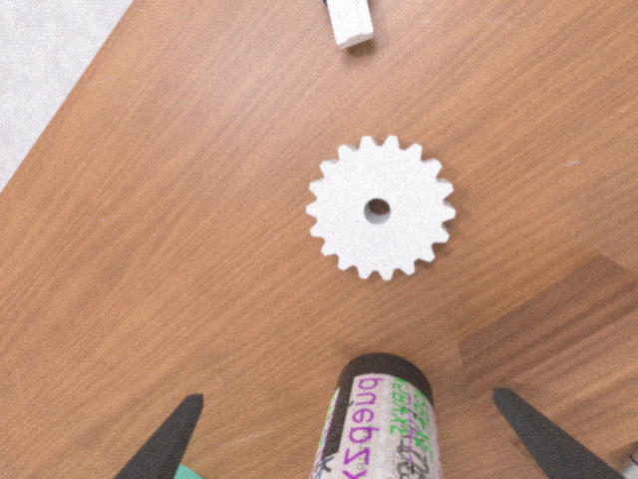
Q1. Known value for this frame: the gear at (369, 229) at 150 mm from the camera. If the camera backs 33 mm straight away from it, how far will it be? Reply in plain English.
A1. It works out to 183 mm.

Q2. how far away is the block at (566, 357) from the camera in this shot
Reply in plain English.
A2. The block at (566, 357) has a depth from the camera of 124 mm.

